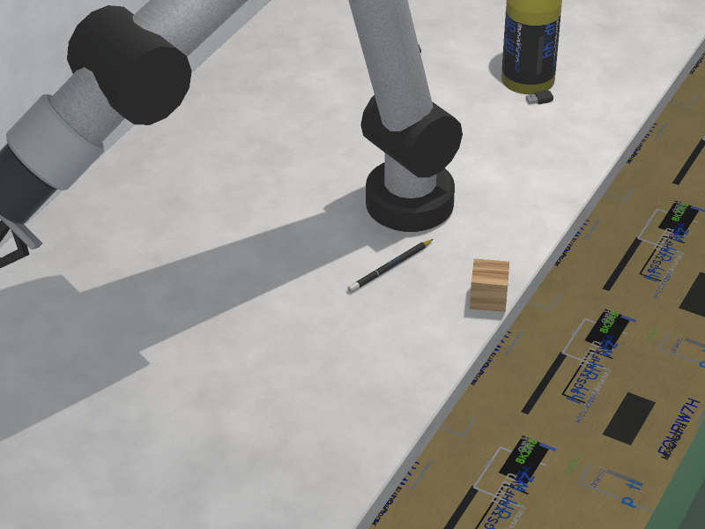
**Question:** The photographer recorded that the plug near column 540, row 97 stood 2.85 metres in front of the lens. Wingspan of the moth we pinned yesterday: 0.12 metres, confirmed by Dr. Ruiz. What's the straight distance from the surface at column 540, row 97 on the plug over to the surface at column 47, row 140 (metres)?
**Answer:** 1.1

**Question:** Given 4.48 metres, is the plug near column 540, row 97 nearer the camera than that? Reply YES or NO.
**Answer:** YES

